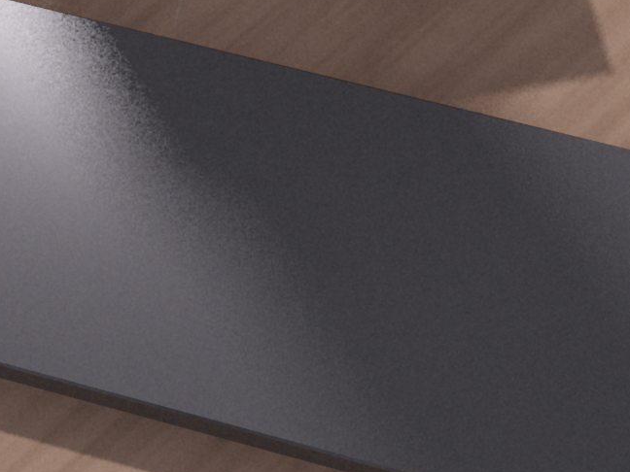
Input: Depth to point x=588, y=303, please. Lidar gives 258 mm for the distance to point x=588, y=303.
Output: 258 mm
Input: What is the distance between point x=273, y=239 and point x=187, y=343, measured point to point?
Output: Around 28 mm
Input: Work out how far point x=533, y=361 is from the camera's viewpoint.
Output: Around 254 mm
